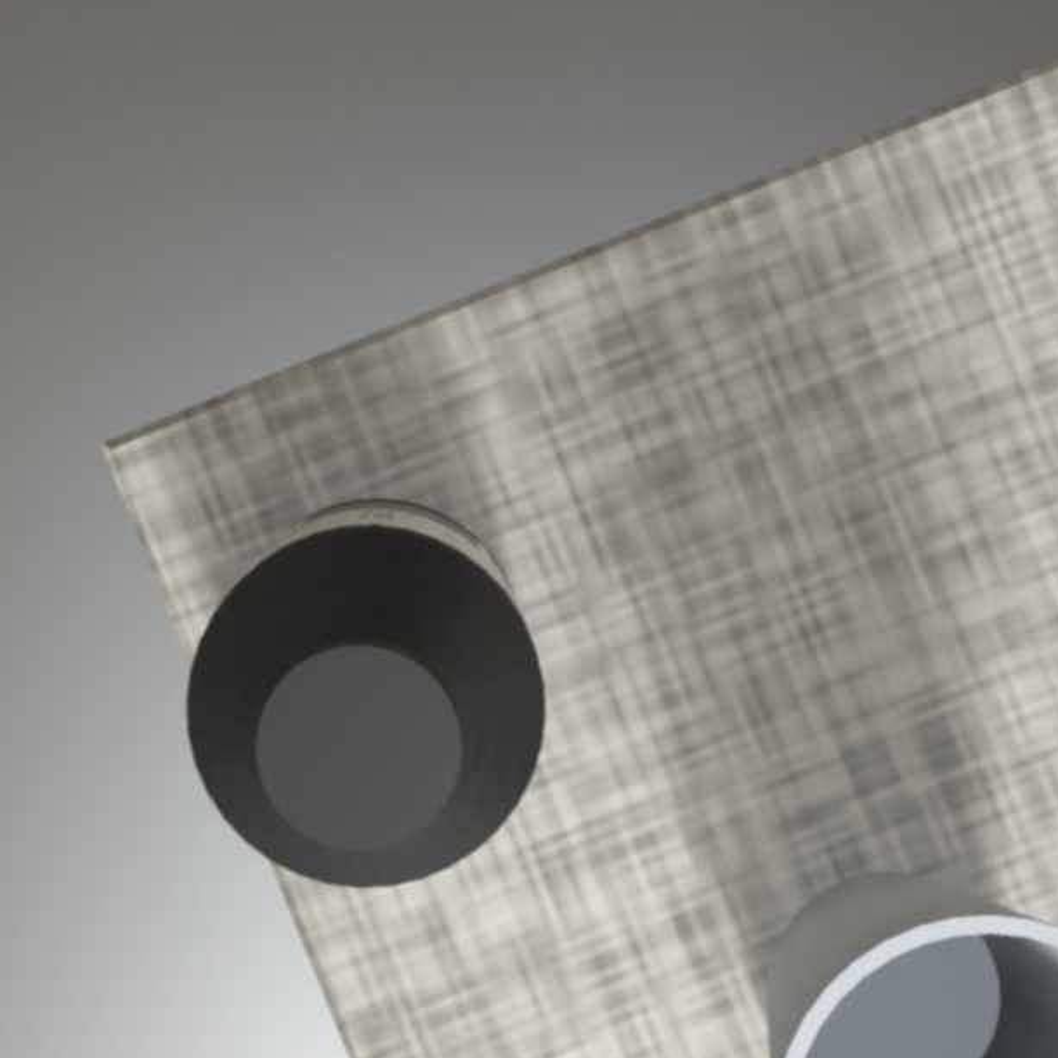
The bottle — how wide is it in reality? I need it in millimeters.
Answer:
57mm
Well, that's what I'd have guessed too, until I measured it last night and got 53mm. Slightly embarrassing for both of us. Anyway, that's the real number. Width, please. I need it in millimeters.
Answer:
53mm
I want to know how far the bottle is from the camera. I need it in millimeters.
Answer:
424mm
